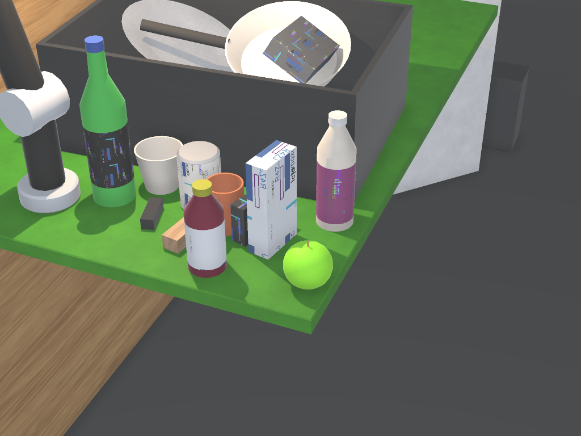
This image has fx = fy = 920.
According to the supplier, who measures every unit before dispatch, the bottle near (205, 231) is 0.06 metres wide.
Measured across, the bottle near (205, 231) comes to 0.06 metres.
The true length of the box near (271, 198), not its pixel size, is 0.18 metres.
